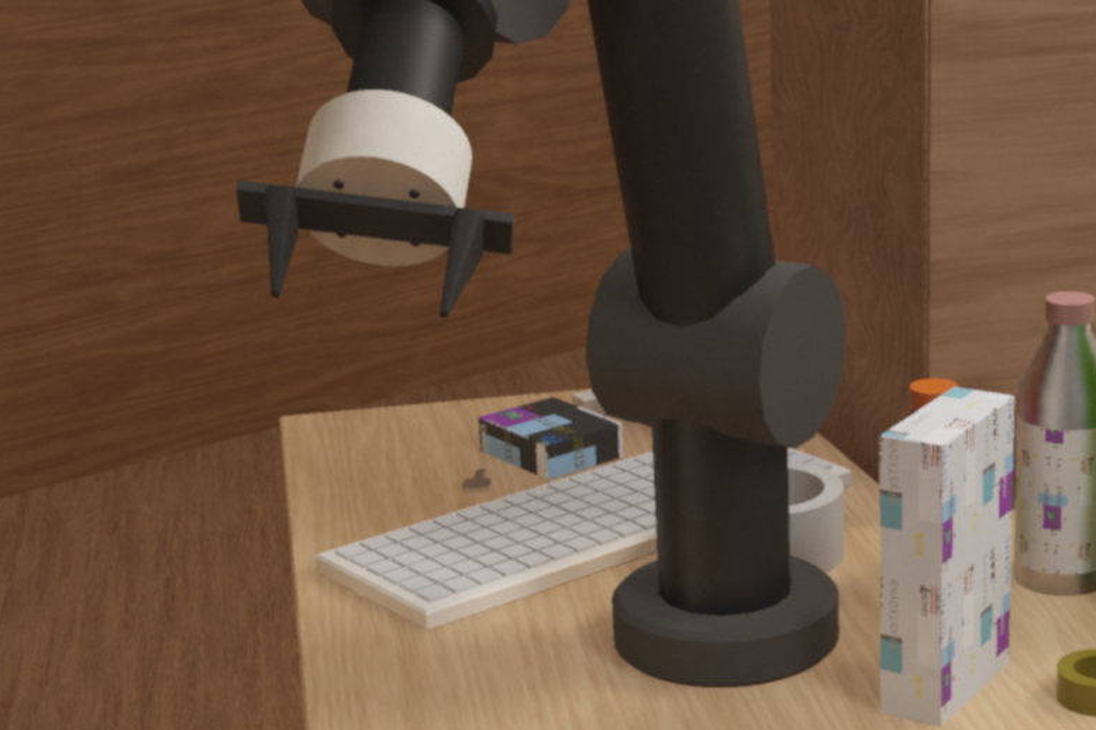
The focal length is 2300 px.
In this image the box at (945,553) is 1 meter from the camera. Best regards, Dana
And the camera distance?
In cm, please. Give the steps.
Depth ≈ 100.0 cm (given)
No estimate is needed, so the answer is 100.0 cm.
